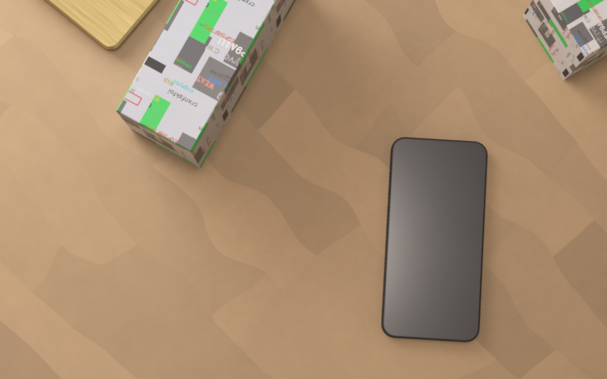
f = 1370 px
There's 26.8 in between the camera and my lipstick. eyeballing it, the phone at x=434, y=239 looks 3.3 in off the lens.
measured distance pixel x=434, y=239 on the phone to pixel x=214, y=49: 9.2 in
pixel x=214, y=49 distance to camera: 40 in
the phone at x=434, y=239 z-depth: 42.7 in
